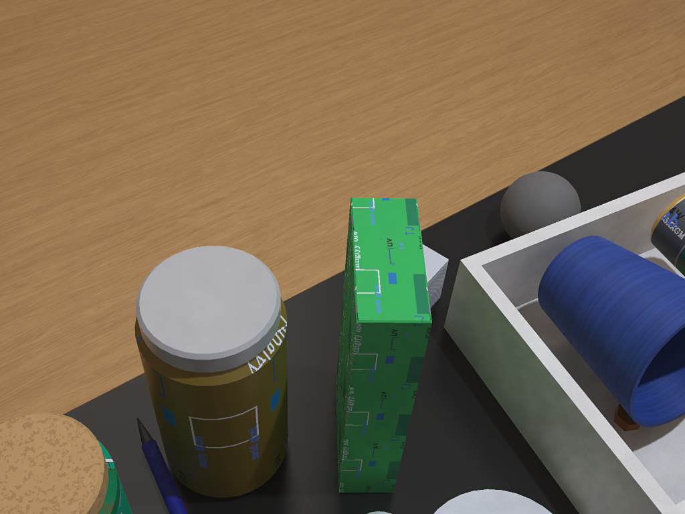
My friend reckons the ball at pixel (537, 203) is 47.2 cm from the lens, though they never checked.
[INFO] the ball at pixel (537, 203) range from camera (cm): 58.7
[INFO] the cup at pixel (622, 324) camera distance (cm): 46.1
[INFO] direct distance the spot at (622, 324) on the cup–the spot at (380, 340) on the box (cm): 17.3
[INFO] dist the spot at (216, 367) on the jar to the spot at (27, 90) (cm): 169.5
